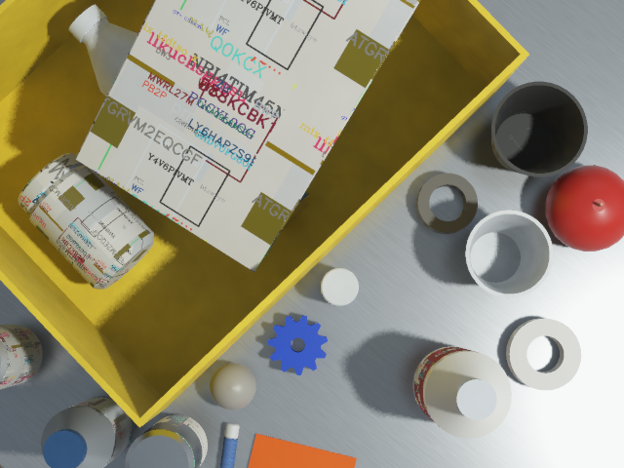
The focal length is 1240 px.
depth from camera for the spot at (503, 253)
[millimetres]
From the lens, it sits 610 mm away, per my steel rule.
610
